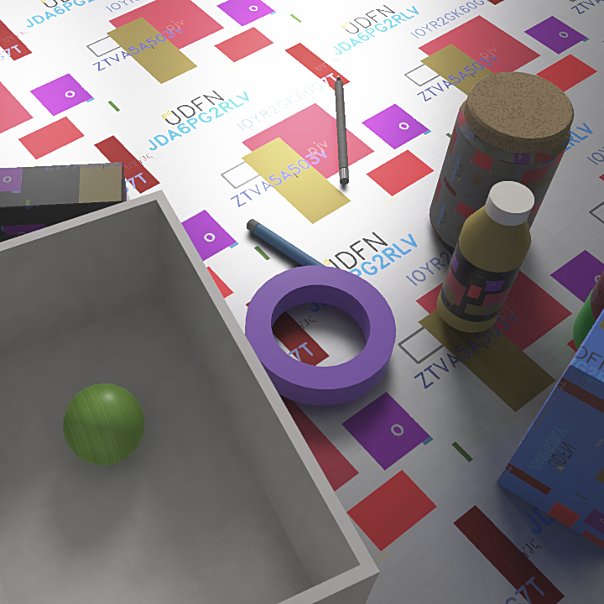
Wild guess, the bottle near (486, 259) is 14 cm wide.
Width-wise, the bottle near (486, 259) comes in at 5 cm.
